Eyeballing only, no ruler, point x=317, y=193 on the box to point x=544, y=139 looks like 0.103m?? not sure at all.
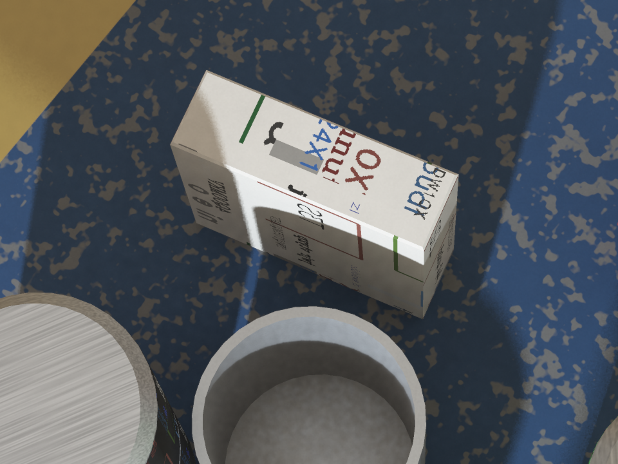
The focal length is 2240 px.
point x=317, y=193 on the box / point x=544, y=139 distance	0.118m.
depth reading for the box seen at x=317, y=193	0.639m.
